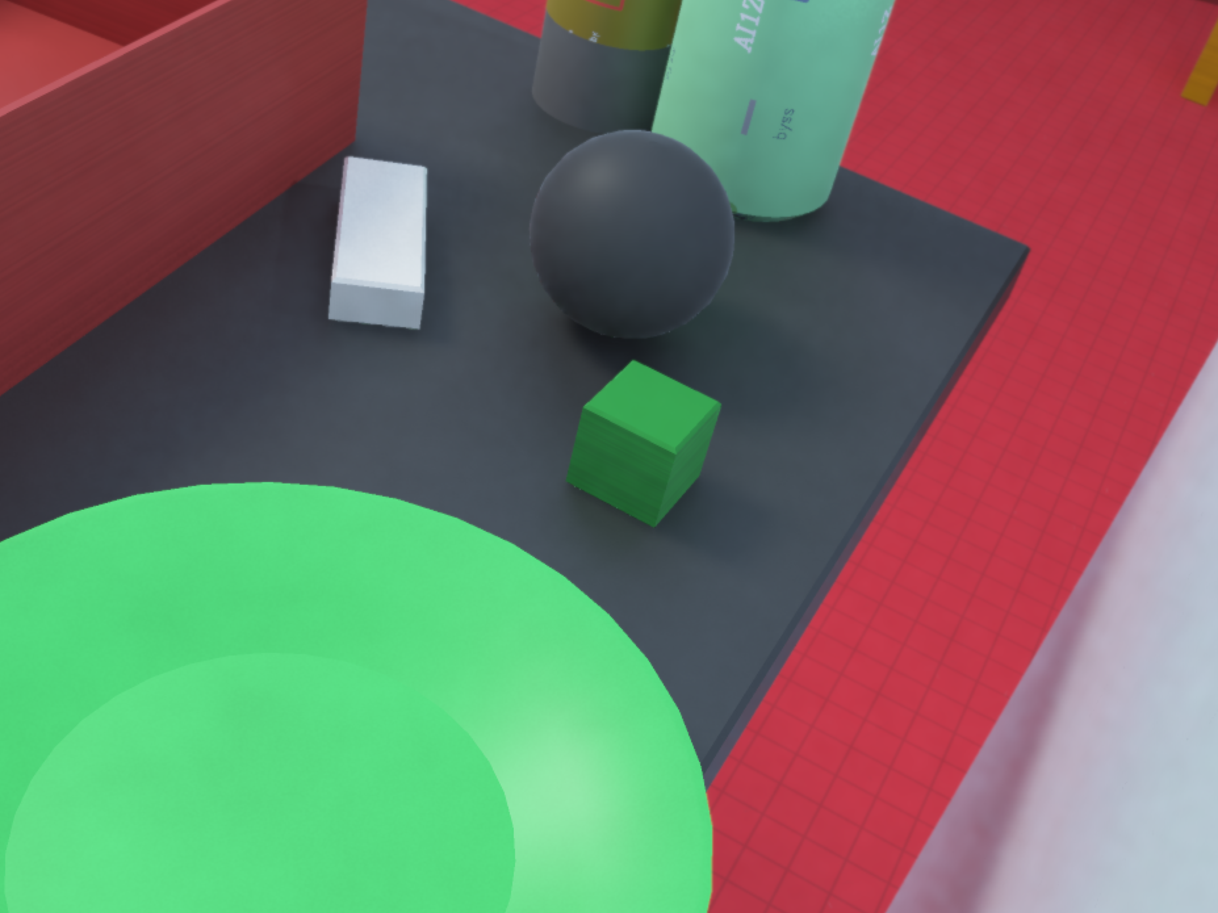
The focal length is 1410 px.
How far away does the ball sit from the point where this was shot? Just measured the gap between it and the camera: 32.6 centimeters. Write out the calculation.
Distance ≈ 32.6 cm (as stated)
Answer: 32.6 cm
